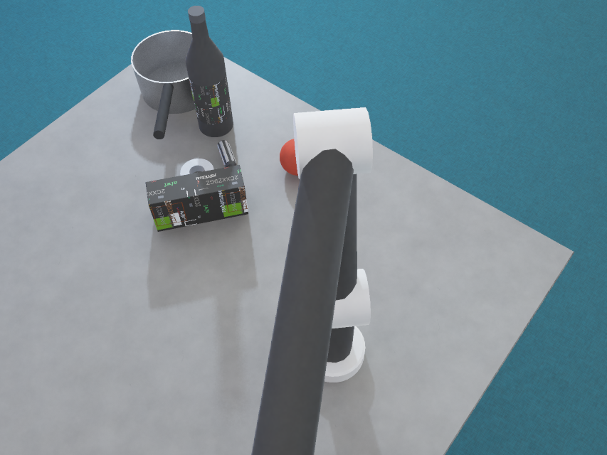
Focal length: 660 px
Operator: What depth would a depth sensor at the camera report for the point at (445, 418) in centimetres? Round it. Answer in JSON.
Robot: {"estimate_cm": 108}
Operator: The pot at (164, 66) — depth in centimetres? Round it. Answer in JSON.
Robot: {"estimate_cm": 155}
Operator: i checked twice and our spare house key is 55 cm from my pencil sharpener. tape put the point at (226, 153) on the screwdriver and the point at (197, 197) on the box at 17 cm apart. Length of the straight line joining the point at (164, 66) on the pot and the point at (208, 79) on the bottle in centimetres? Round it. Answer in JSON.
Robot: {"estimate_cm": 30}
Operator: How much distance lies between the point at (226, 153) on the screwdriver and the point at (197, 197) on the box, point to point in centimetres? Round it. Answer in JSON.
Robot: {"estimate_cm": 17}
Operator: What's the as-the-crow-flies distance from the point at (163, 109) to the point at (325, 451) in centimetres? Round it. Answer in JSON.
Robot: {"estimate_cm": 71}
